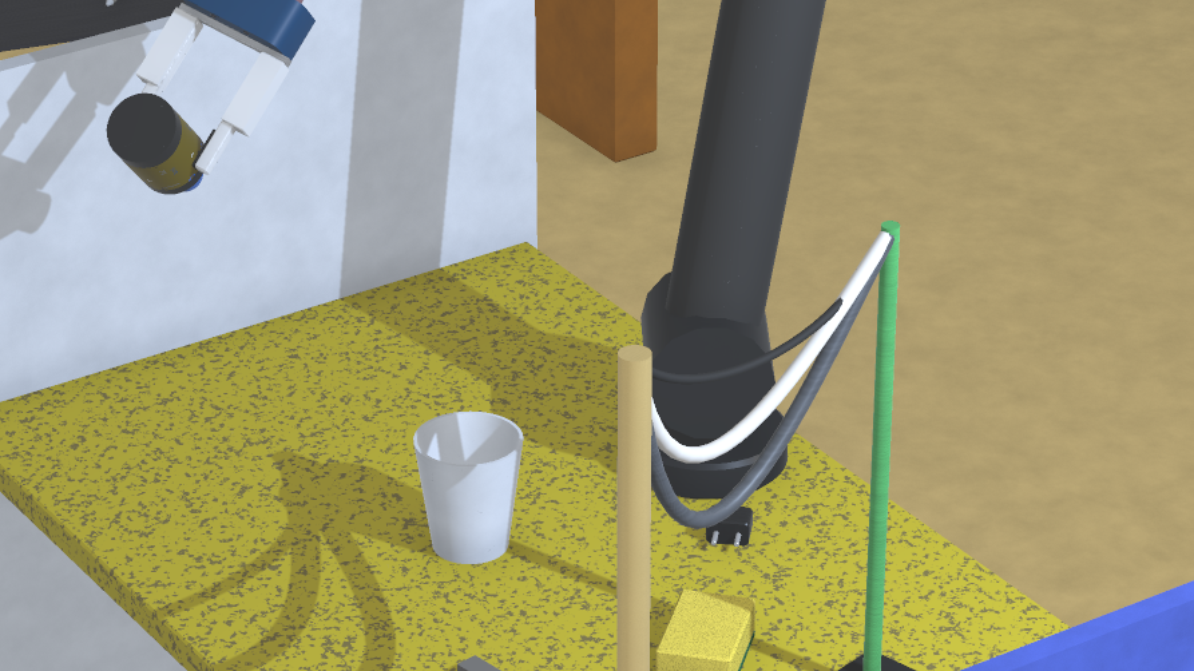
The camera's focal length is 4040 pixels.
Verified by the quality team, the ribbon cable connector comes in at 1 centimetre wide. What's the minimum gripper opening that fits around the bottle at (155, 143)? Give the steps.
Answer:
Depth ≈ 328.4 cm
Endpoints: (133, 170), (183, 120)
Size in the image = sqrt((183 - 133)^2 + (170 - 120)^2) = 71 px
Real size = depth * size in the image / focal length = 328.4 * 71 / 4040 = 5.8 cm
